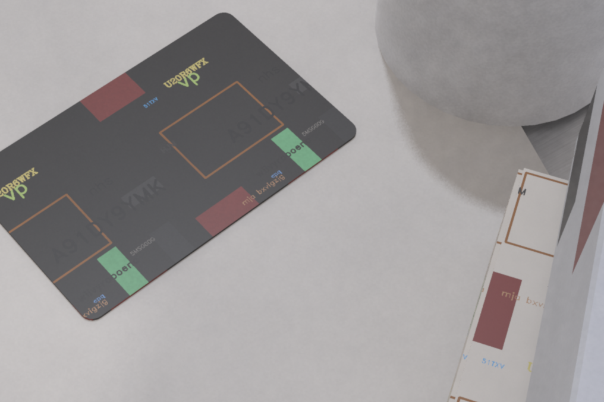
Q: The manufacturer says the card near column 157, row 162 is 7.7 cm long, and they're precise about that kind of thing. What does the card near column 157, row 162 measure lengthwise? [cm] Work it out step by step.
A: Real span = 7.7 cm (from the question)
There's nothing to calculate: the length is 7.7 cm.
